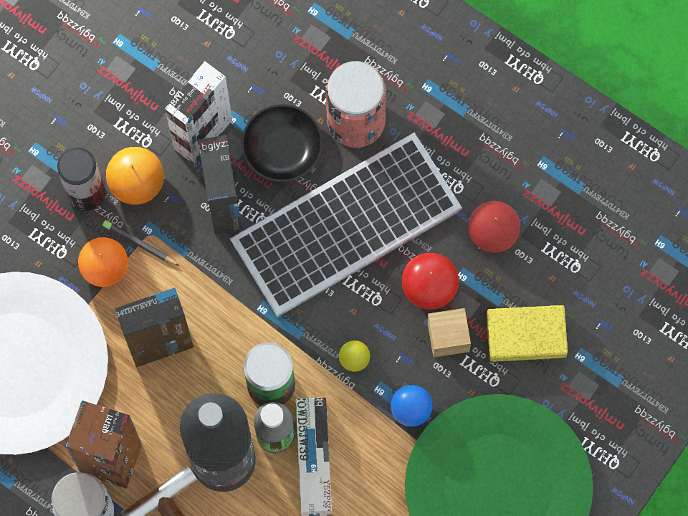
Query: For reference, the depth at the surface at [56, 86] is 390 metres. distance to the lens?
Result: It looks closer to 3.8 metres, so I'd double-check that 390 metres.
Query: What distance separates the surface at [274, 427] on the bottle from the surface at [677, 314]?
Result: 0.6 metres.
